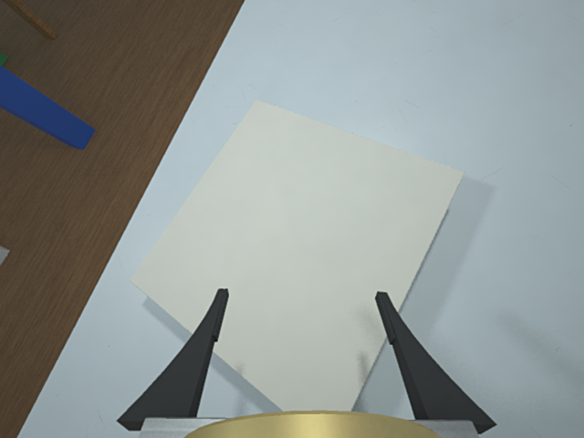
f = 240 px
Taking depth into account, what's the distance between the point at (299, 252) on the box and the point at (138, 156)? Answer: 50.8 inches
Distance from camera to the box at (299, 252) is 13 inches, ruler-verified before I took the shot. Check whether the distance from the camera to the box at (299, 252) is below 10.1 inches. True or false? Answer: false
